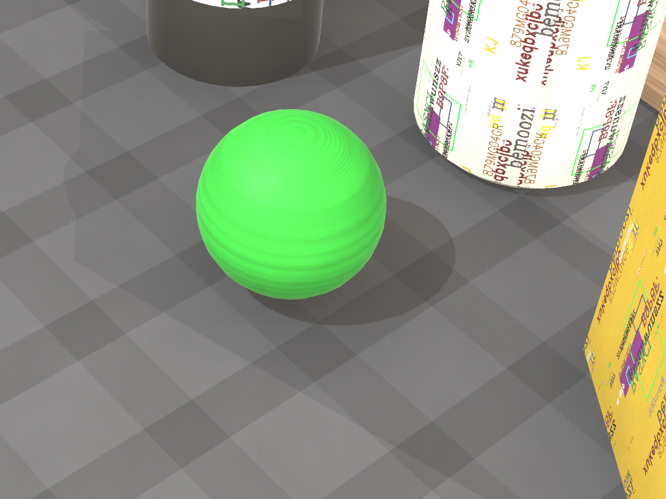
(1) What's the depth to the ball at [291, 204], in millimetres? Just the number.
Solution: 452
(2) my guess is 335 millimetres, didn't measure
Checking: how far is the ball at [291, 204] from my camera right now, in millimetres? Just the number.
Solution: 452
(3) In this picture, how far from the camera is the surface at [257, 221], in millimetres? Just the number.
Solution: 454
